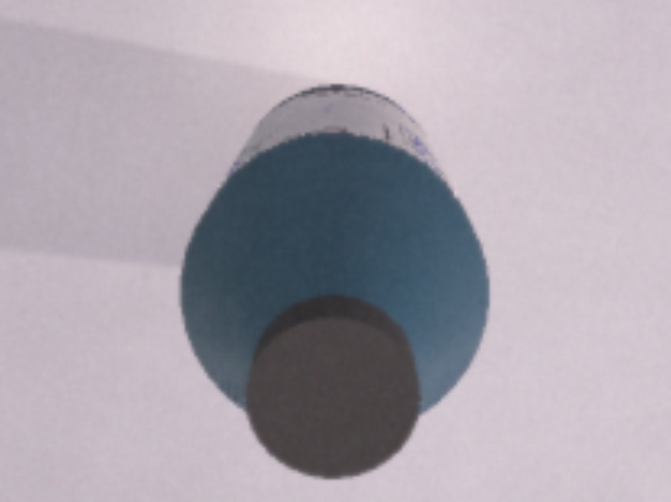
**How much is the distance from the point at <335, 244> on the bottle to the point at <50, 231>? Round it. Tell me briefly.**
roughly 19 centimetres

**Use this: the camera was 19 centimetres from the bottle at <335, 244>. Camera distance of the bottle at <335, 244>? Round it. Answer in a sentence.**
The stated value is 19 centimetres.

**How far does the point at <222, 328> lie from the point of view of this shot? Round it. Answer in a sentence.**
The depth is 20 centimetres.

